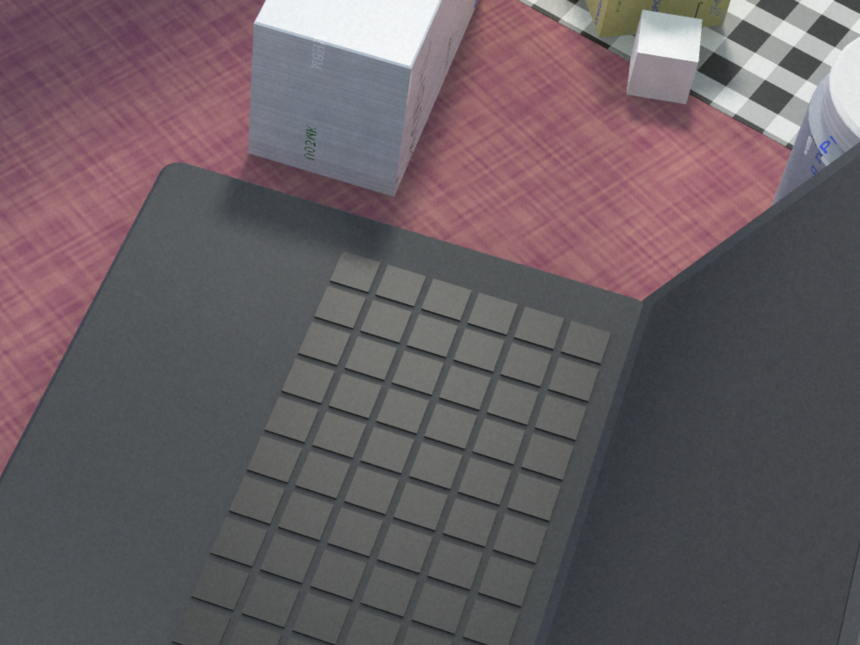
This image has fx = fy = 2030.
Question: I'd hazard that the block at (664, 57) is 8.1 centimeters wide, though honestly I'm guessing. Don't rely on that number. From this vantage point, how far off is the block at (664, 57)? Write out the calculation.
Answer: Physical size: about 2.9 cm
Edges: (631, 51), (697, 62)
Size in the image = sqrt((697 - 631)^2 + (62 - 51)^2) = 67 px
Depth = focal length * physical size / size in the image = 2030 * 2.9 / 67 = 87.9 cm
